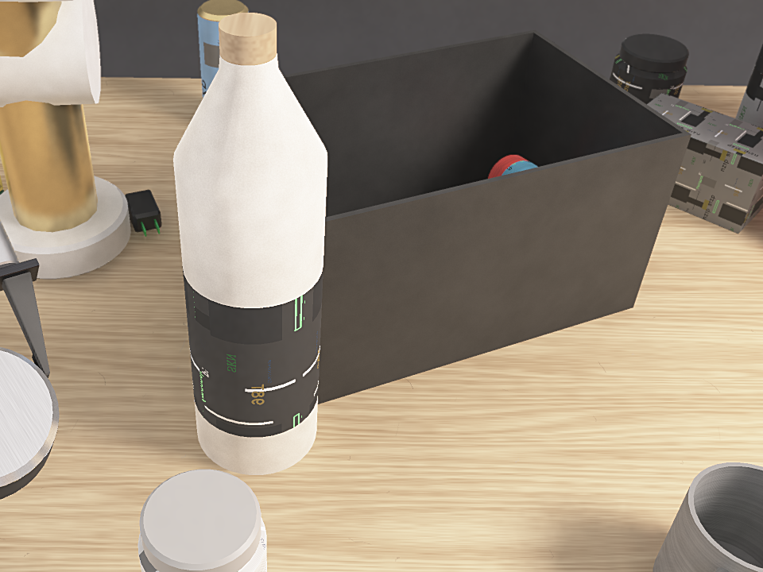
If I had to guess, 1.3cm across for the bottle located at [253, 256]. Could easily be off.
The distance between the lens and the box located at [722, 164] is 83cm.
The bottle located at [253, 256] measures 8.4cm across.
